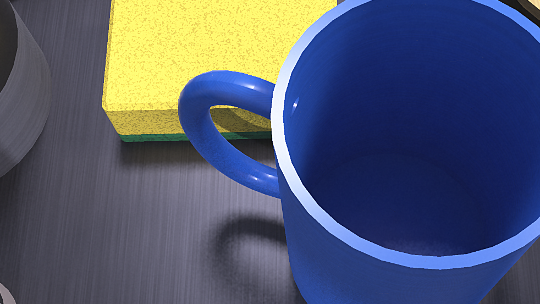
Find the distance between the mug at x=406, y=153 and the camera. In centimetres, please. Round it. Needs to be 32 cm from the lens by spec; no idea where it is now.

Its depth is about 30 cm.

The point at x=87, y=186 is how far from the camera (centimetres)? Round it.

It's roughly 31 cm from the lens.

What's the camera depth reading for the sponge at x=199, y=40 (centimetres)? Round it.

Roughly 30 cm from the viewpoint.

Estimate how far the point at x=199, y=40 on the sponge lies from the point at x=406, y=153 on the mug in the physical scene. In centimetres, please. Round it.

It comes to 9 cm.

